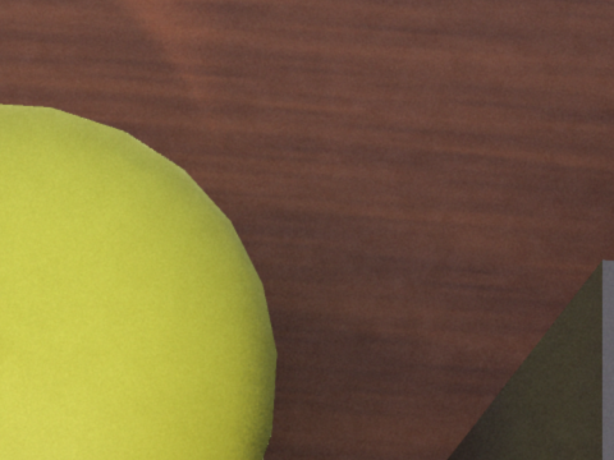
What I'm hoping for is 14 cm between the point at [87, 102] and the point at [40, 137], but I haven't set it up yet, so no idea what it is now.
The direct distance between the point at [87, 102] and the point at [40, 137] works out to 6.8 cm.
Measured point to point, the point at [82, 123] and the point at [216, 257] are 2.9 cm apart.
